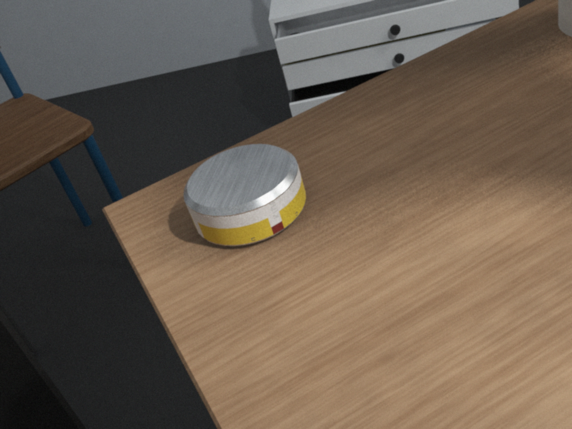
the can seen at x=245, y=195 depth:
18 inches
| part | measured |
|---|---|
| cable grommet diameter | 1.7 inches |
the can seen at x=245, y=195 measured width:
3 inches
